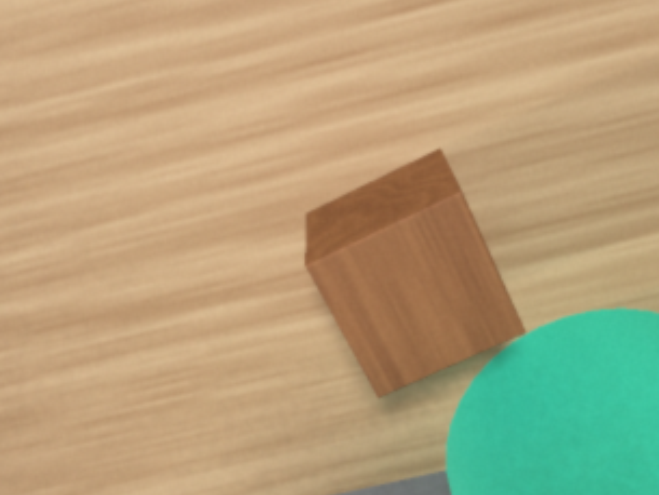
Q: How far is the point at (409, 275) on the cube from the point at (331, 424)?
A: 0.066 m
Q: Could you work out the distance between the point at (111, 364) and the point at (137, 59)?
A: 0.074 m
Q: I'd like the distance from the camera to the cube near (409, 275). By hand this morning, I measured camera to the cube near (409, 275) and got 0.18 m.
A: 0.18 m
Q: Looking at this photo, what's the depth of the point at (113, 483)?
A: 0.233 m
